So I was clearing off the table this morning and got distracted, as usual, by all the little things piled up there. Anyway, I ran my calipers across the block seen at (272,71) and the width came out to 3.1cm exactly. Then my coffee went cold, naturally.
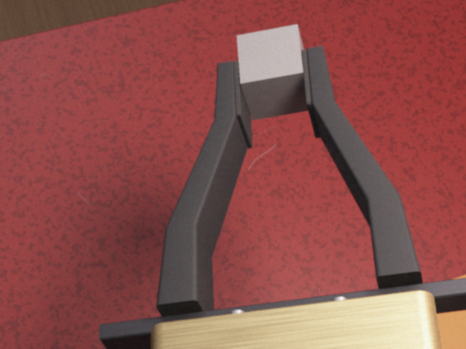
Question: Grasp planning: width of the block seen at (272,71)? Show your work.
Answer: True span = 3.1 cm (as stated)
No estimate is needed, so the answer is 3.1 cm.
